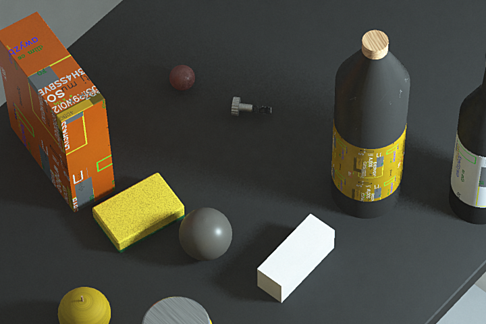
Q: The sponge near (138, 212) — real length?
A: Approximately 0.3 ft.
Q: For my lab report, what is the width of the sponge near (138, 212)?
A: Approximately 0.2 ft.
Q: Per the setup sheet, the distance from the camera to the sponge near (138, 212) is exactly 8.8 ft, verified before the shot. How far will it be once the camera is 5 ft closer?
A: 3.8 ft.
